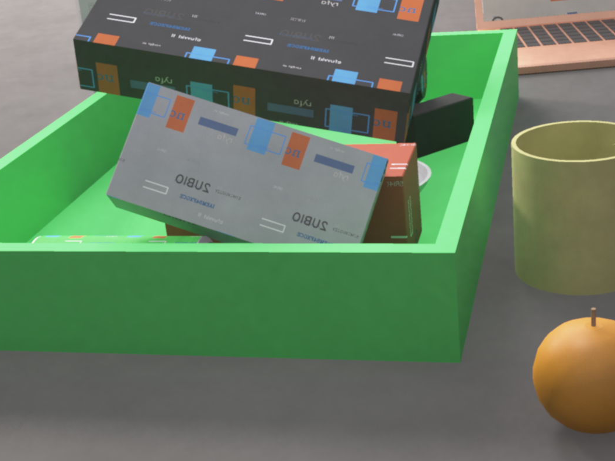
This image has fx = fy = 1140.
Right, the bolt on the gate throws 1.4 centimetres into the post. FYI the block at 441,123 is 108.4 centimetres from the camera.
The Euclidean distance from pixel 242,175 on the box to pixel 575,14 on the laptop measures 87.2 centimetres.
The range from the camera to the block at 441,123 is 108.4 centimetres.
